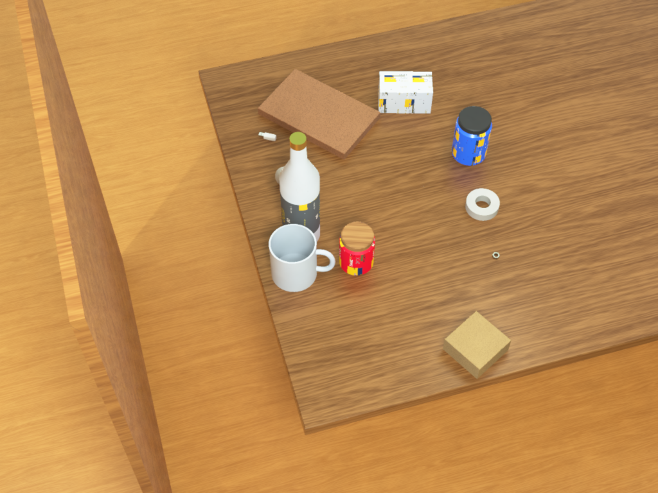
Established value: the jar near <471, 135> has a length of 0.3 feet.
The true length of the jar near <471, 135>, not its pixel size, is 0.3 feet.
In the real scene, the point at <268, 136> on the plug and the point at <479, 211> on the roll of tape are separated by 1.2 feet, point to point.
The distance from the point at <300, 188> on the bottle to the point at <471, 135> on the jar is 1 foot.
